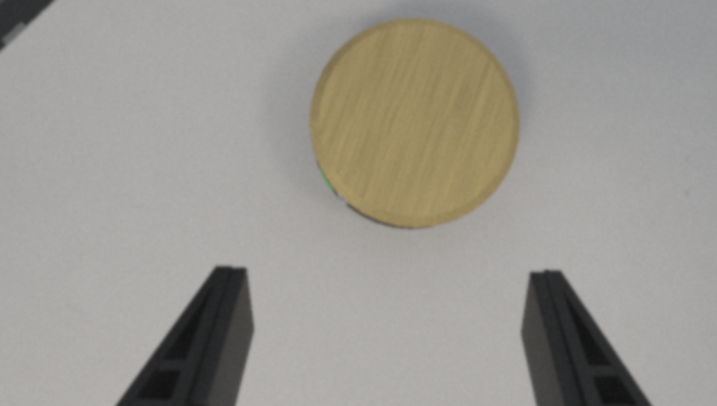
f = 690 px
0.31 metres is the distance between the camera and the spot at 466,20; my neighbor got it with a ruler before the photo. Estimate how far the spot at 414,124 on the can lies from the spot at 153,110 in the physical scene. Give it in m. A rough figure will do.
approximately 0.12 metres
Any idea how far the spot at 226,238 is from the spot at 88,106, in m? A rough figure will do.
approximately 0.08 metres
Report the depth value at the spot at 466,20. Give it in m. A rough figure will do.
0.31 metres
